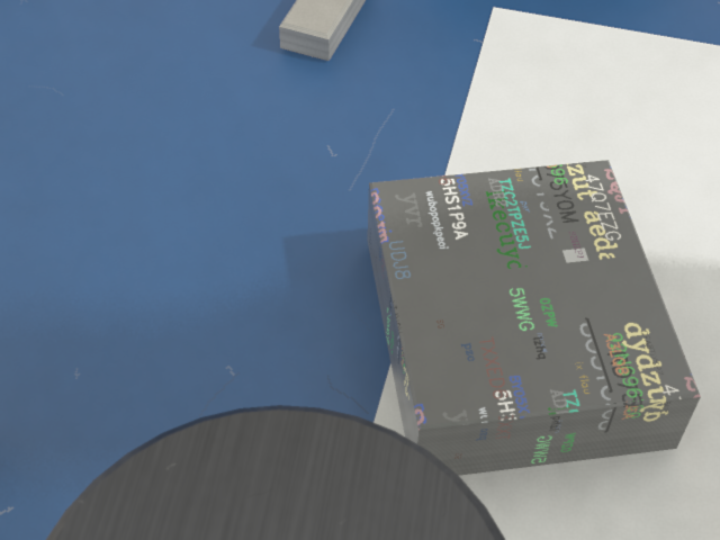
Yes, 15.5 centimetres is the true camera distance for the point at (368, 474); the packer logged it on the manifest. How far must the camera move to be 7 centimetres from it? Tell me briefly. That comes to 8.5 centimetres.
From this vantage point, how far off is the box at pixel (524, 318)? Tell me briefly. 29.7 centimetres.
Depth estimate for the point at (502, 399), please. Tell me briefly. The camera is 28.1 centimetres from the point at (502, 399).
